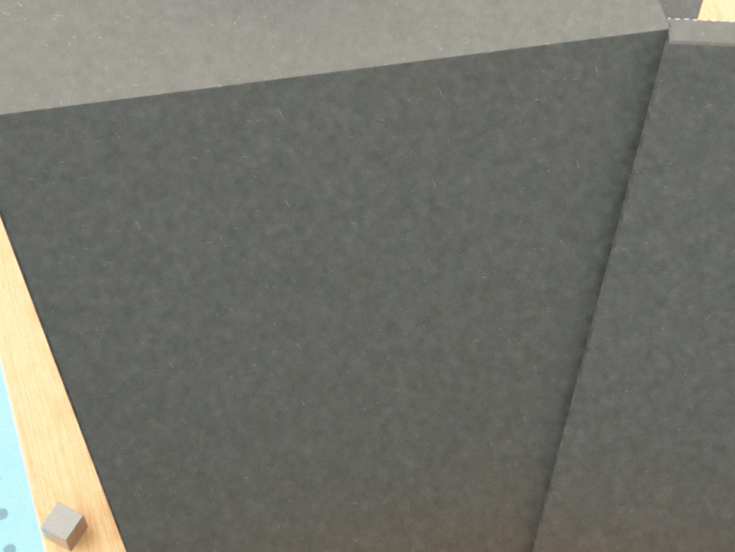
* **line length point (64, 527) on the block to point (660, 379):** 56.9 centimetres
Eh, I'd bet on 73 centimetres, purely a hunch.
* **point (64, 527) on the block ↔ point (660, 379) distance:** 56.9 centimetres
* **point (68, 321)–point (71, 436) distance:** 58 centimetres
